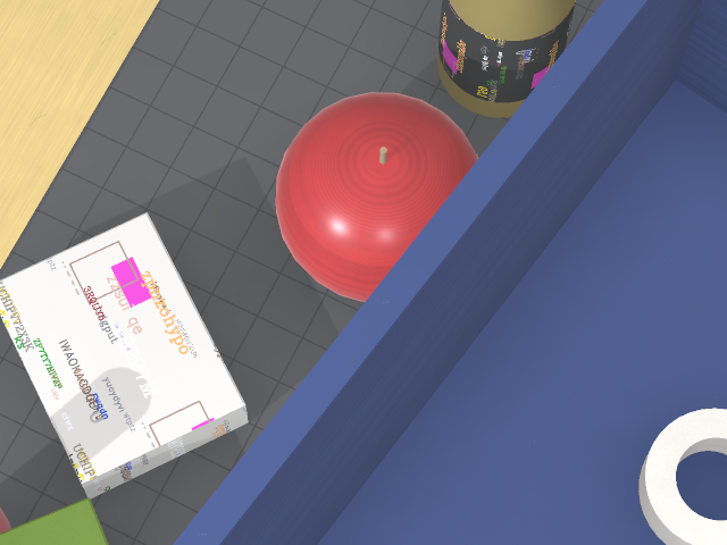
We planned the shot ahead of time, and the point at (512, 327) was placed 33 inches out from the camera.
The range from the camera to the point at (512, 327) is 33 inches.
